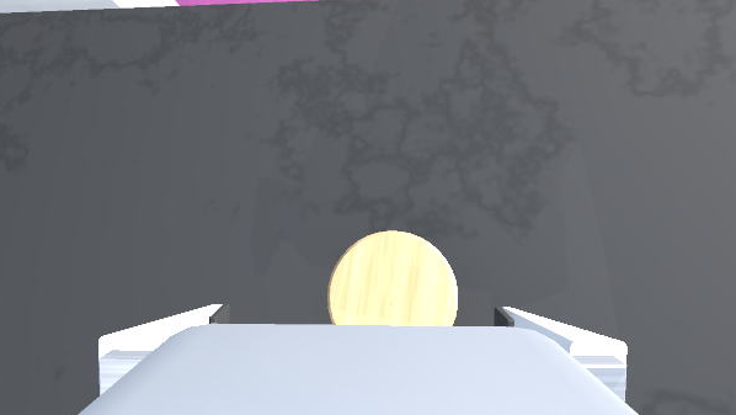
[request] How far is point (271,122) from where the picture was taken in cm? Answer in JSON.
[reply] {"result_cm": 21}
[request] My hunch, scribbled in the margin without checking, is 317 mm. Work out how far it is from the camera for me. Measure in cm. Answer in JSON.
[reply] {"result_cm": 21}
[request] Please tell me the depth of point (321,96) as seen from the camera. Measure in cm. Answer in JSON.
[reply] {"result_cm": 20.9}
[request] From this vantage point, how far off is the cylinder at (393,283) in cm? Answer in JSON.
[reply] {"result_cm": 15.6}
